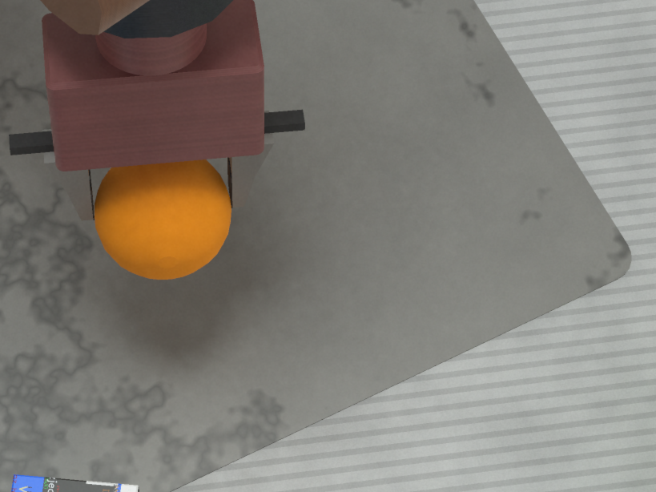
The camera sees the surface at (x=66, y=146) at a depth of 90 cm.
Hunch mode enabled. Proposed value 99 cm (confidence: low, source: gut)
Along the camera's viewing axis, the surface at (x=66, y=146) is 90 cm out.
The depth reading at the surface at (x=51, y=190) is 111 cm.
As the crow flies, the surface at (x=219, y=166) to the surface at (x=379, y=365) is 14 cm.
